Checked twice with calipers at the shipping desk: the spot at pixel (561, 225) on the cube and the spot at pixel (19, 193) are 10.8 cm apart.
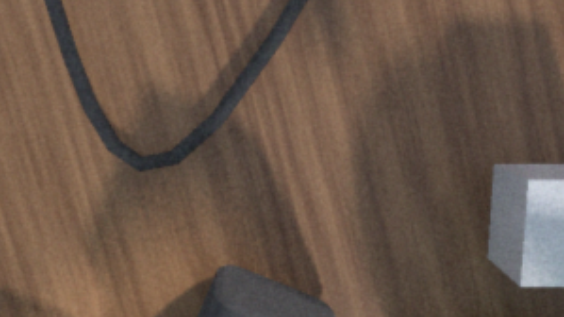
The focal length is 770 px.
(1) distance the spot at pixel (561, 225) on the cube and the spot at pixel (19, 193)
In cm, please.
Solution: 10.8 cm
